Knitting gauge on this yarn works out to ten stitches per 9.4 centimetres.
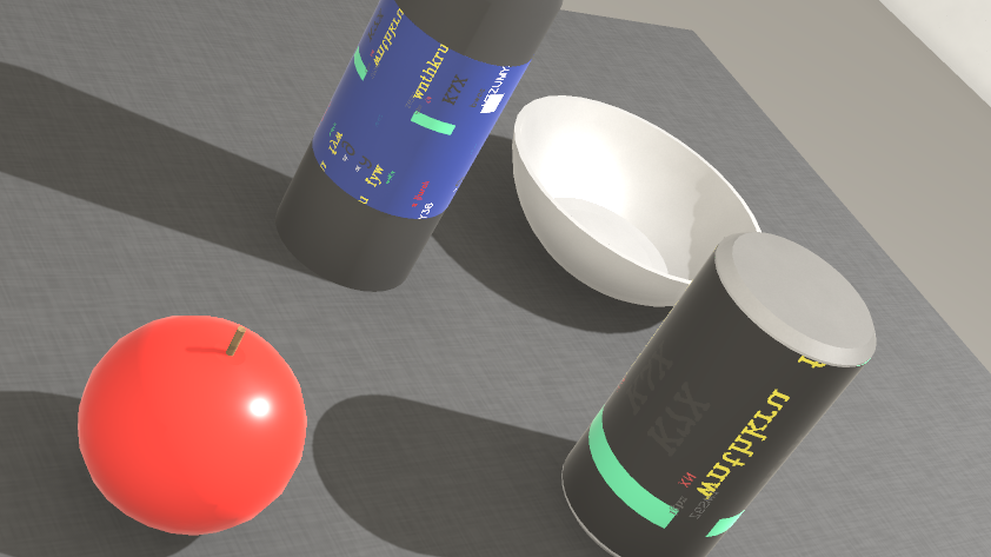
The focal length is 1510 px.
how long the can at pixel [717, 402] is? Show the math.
Depth ~ 55.2 cm
Edges: (597, 542), (826, 262)
Span in the image = sqrt((826 - 597)**2 + (542 - 262)**2) = 362 px
Actual span = depth * span in the image / focal length = 55.2 * 362 / 1510 = 13.2 cm
